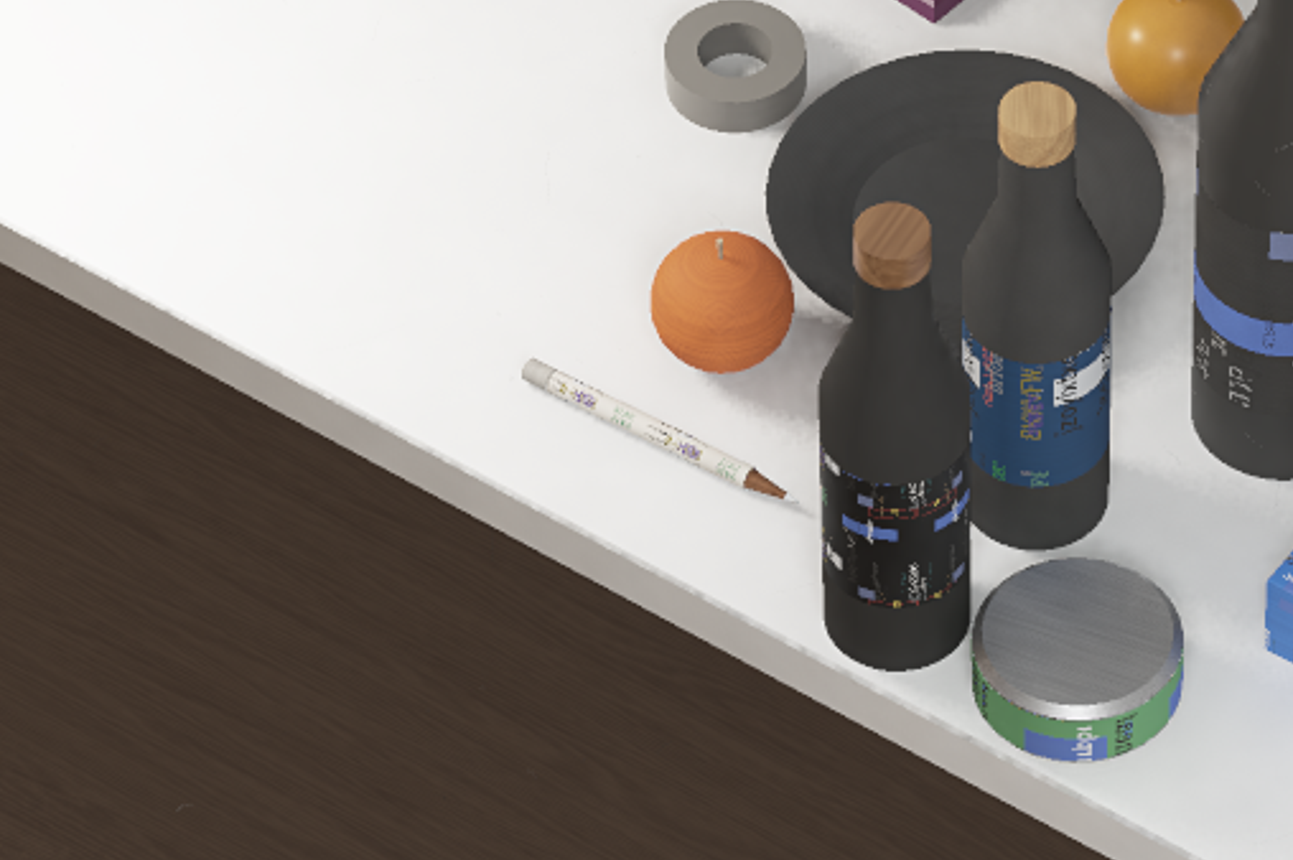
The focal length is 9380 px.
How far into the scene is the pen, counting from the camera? around 386 cm
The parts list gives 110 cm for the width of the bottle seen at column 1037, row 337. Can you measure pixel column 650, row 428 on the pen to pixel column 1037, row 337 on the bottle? around 21 cm
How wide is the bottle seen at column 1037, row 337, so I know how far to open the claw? About 6 cm, going by the photo. Is 110 cm a typo?
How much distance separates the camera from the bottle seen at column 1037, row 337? around 373 cm
